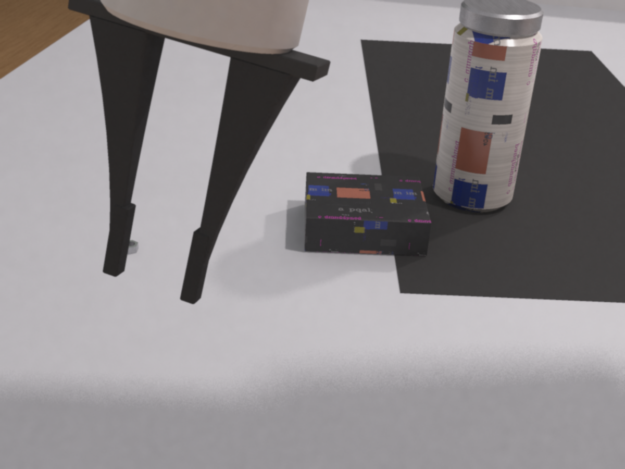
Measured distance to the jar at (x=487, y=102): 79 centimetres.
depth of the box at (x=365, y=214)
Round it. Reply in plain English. 76 centimetres.
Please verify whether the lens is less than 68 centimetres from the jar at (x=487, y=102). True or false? False
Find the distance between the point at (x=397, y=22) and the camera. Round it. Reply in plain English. It's 145 centimetres away.
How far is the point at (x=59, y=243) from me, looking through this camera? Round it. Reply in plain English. 76 centimetres from the camera.
